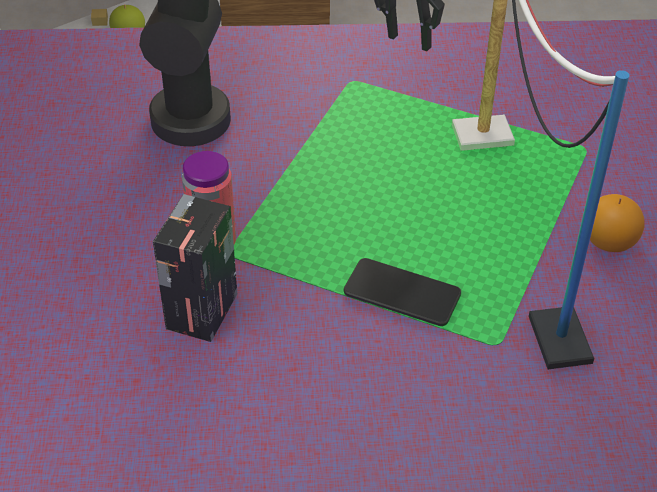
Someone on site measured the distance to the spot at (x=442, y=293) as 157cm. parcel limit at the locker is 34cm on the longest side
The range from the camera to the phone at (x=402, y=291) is 157cm.
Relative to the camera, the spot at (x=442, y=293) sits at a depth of 157cm.
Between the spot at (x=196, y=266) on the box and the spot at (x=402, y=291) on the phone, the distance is 30cm.
